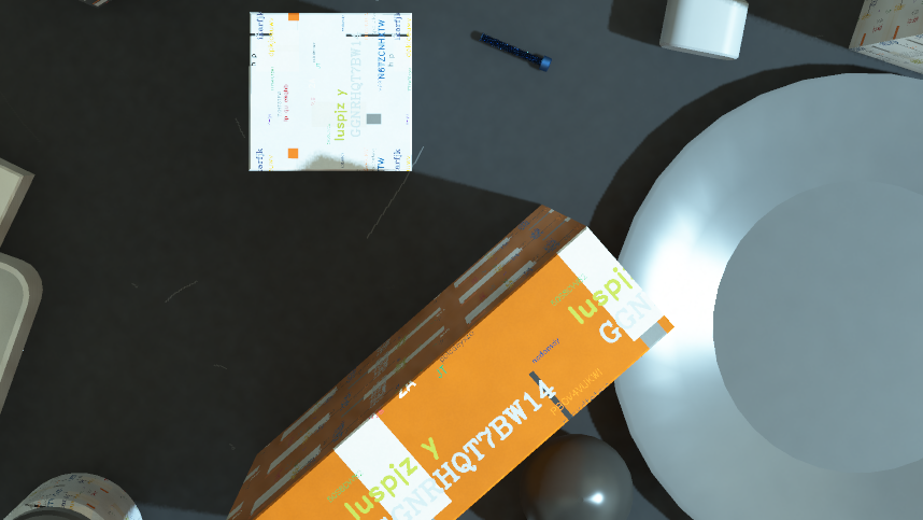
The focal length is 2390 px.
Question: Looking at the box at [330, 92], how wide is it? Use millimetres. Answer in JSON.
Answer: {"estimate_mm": 70}

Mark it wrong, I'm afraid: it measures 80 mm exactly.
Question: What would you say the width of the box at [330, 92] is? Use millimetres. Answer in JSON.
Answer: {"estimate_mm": 80}

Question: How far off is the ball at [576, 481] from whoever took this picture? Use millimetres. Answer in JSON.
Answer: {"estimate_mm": 1352}

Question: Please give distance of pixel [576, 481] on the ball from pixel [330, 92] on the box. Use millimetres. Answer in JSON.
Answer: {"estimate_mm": 304}

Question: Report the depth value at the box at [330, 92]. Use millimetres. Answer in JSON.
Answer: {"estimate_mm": 1186}

